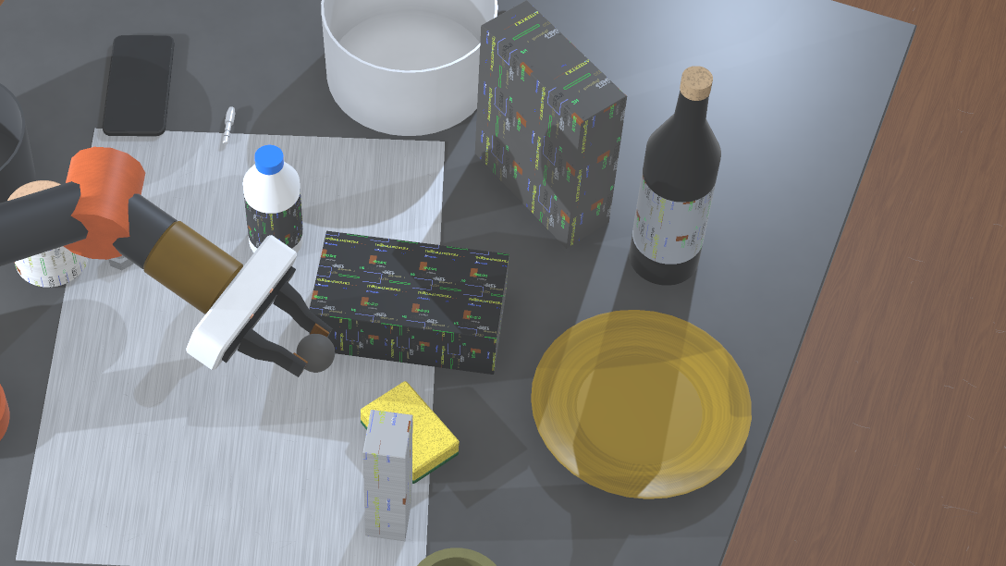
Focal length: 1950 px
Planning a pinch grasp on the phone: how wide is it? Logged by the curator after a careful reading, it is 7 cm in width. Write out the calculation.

True size ≈ 7.0 cm (as stated)
Answer: 7.0 cm
